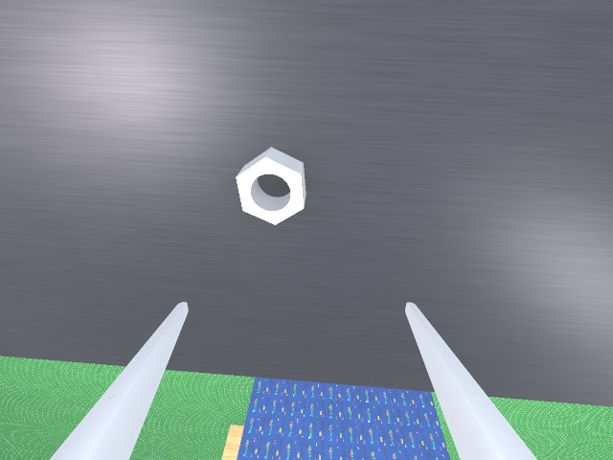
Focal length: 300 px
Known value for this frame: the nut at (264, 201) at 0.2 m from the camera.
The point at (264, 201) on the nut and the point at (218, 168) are 0.038 m apart.
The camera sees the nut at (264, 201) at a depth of 0.2 m.
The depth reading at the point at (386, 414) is 1.433 m.
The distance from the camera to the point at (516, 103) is 0.17 m.
